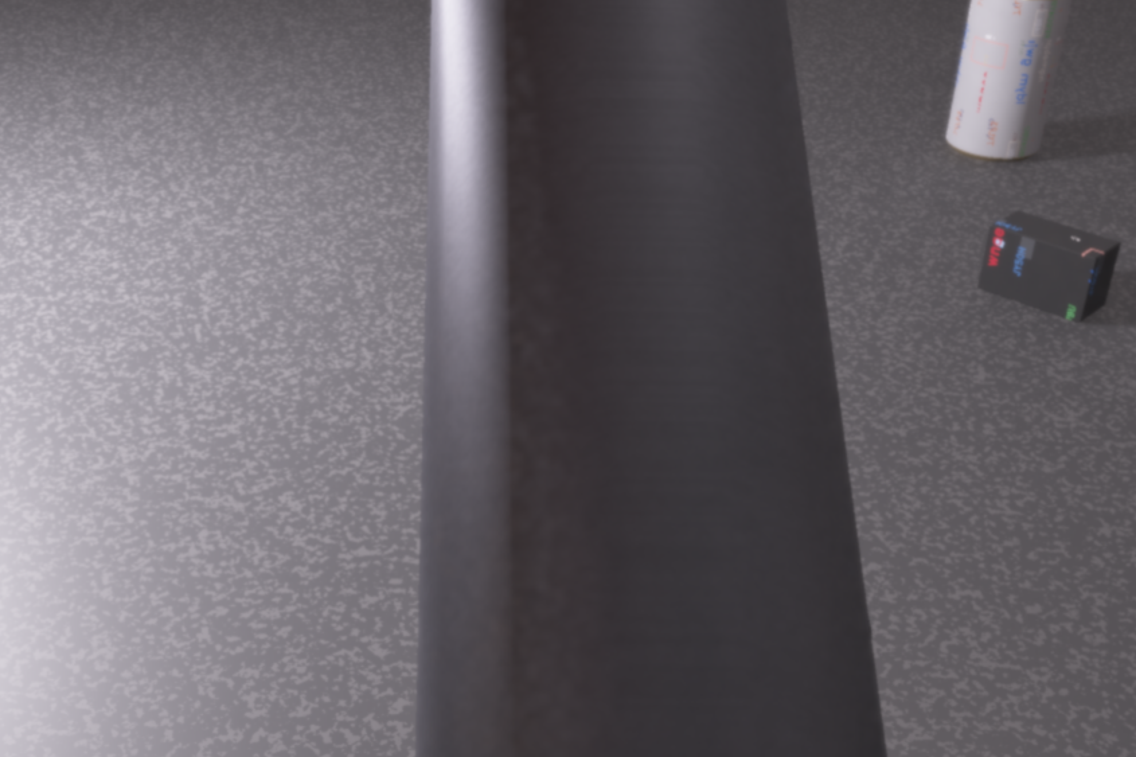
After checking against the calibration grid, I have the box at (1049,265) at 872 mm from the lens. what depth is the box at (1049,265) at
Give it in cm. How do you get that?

Depth = 87.2 cm (given)
So the depth is 87.2 cm.
